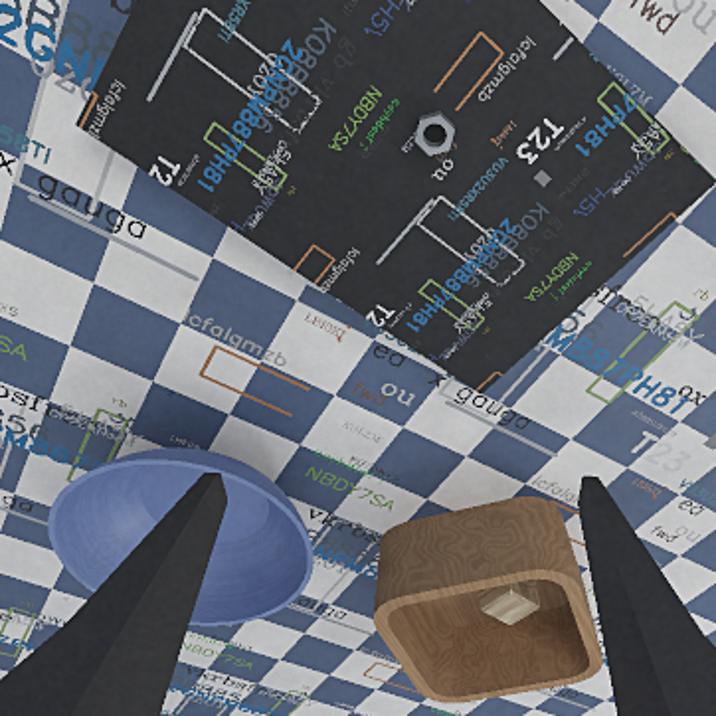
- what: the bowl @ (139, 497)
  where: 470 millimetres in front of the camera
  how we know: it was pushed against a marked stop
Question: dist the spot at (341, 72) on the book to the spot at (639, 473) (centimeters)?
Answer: 35.1

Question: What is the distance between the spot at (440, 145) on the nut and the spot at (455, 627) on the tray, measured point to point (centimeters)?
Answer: 45.1

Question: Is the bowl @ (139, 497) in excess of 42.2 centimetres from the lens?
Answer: Yes.

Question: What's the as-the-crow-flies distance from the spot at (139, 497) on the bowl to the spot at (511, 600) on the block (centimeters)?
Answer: 29.9

